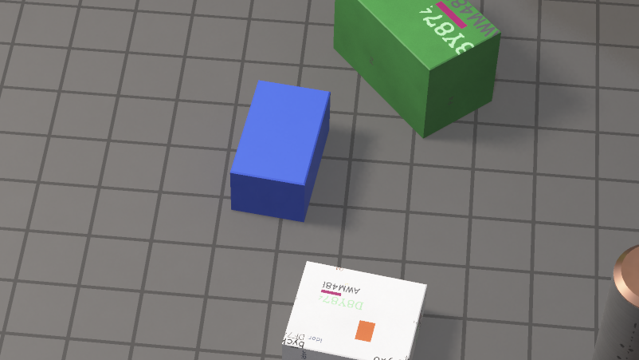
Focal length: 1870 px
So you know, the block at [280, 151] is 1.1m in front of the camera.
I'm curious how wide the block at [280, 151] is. 0.05m
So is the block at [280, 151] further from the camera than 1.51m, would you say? nope
